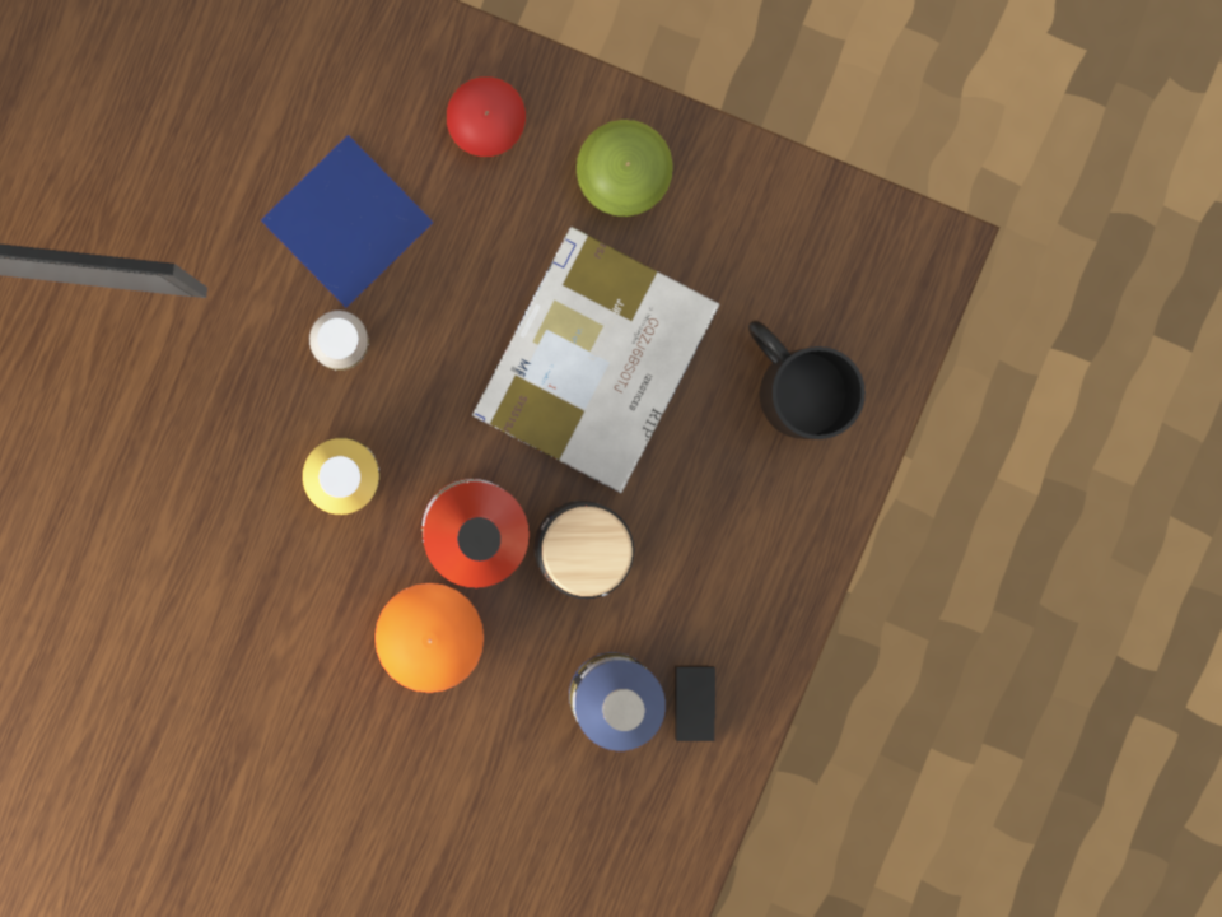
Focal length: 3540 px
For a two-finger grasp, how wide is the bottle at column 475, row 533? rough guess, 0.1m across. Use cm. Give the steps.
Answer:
Depth: about 252.9 cm
Opposite edges: (423, 533), (527, 533)
Size in the image = 527 - 423 = 104 px
Physical size = depth * size in the image / focal length = 252.9 * 104 / 3540 = 7.4 cm
